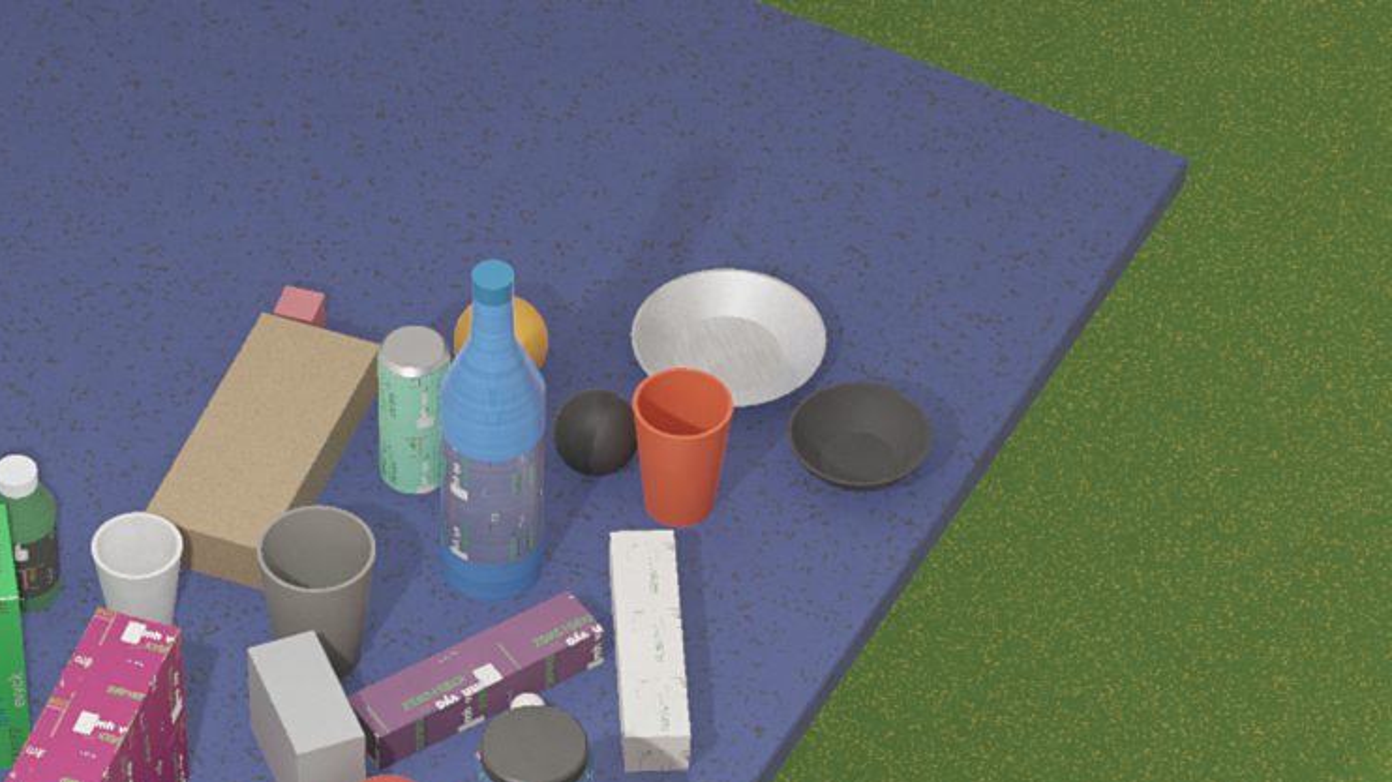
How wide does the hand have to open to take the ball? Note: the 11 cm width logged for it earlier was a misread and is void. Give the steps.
Depth ≈ 433.2 cm
Endpoints: (554, 432), (635, 432)
Size in the image = 635 − 554 = 81 px
Focal length ≈ 5780 px
Physical size = depth × size in the image / focal length = 433.2 × 81 / 5780 = 6.1 cm
